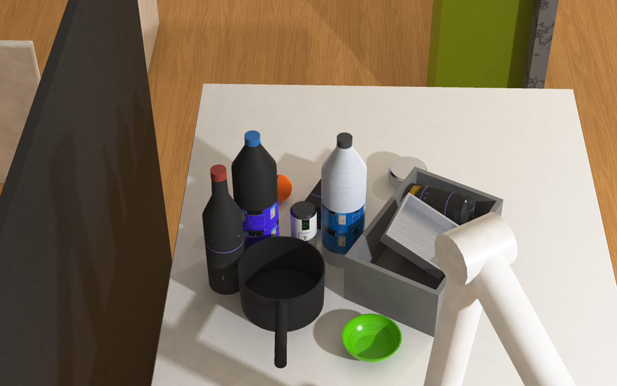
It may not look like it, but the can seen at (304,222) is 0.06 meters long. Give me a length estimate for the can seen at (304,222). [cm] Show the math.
True size ≈ 6.0 cm, as given
Answer: 6.0 cm
